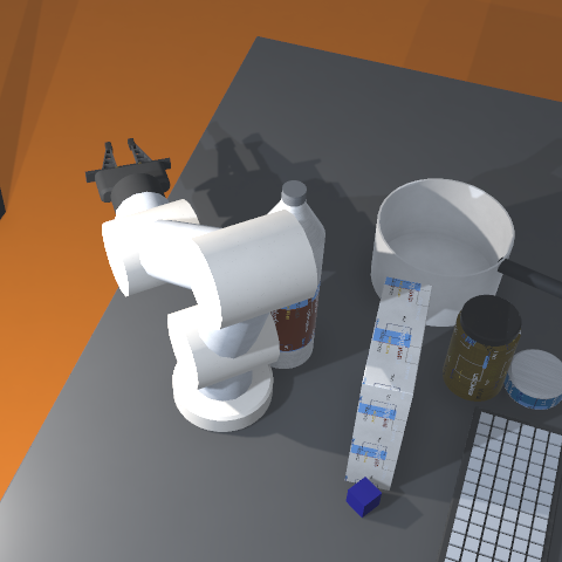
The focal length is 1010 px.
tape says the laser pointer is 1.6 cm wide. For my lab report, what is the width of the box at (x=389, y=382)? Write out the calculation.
Depth ≈ 115.7 cm
Edges: (363, 378), (413, 388)
Size in pixels = sqrt((413 - 363)^2 + (388 - 378)^2) = 51 px
Actual size = depth * size in pixels / focal length = 115.7 * 51 / 1010 = 5.8 cm
